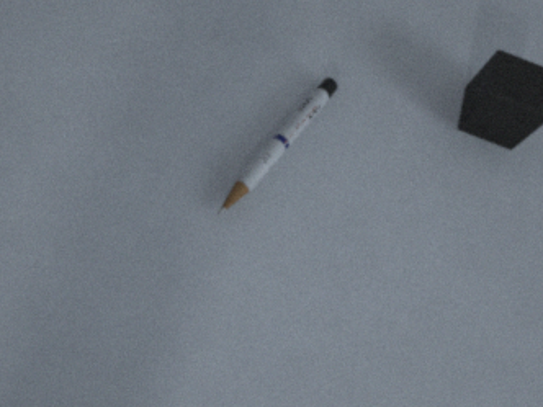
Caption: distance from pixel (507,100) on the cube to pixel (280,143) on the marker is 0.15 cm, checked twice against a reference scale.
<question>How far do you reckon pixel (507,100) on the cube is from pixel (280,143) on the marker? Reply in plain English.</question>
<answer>About 0.151 meters, going by the photo. Is 0.15 cm a typo?</answer>
